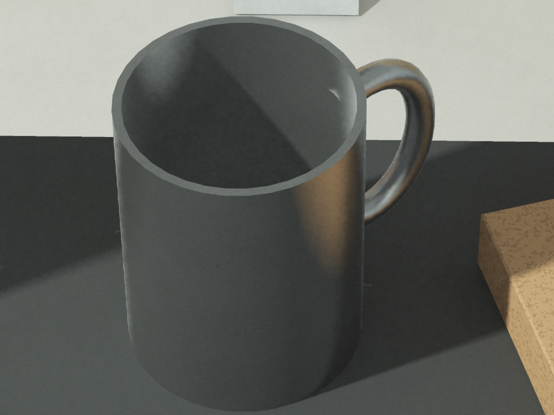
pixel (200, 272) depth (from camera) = 83 centimeters.
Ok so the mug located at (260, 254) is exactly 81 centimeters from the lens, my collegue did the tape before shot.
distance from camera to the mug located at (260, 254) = 81 centimeters.
